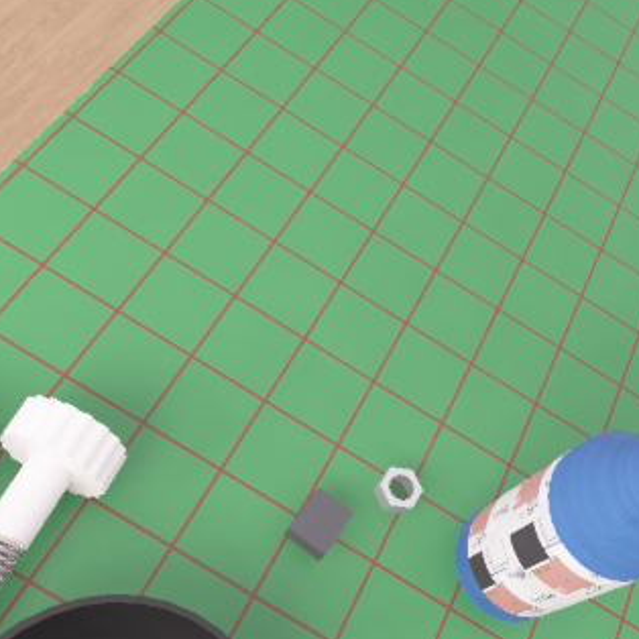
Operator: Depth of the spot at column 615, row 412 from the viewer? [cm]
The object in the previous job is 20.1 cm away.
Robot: 49.2 cm
